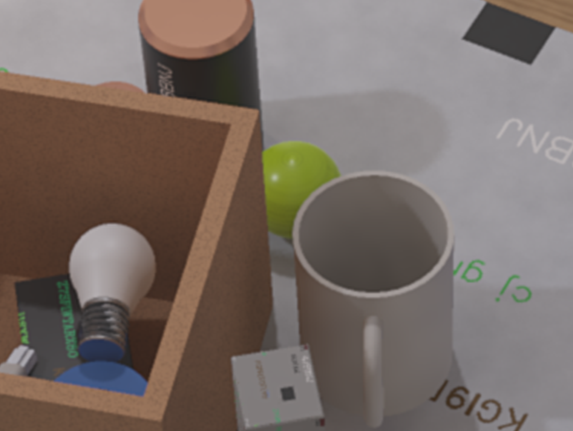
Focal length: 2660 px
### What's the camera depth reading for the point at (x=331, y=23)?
166cm

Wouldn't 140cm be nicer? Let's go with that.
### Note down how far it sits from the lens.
166cm

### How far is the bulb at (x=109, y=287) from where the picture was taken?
140cm

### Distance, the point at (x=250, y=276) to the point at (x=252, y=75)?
14cm

